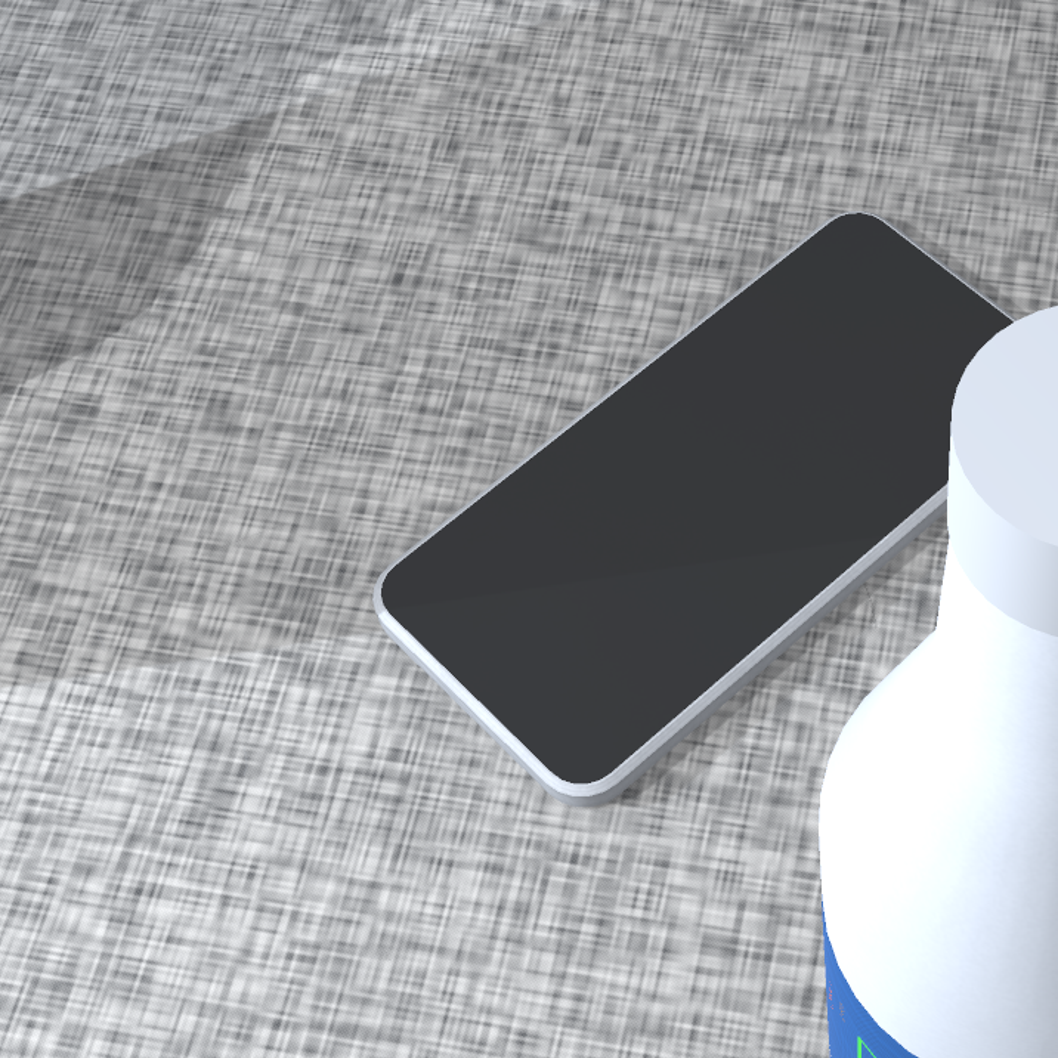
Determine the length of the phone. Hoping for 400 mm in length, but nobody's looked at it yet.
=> 148 mm
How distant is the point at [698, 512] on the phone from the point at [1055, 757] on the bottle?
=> 238 mm
